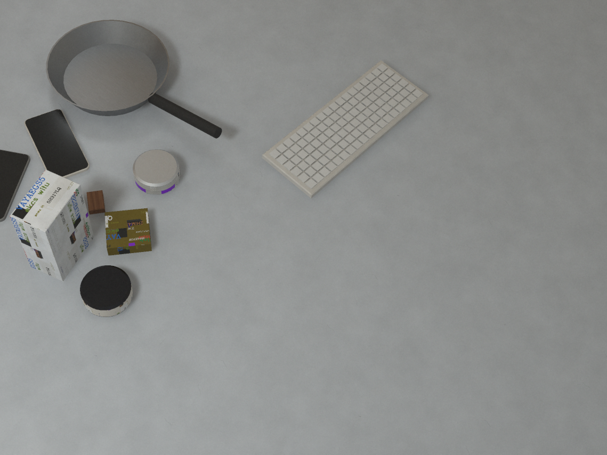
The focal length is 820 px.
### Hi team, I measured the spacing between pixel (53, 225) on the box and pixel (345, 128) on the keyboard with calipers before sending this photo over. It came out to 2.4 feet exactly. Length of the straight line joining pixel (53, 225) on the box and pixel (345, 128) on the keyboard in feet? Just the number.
2.4

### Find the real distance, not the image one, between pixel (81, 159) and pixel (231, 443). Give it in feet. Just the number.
2.4

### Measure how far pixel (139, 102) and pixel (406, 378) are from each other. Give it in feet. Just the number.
2.8

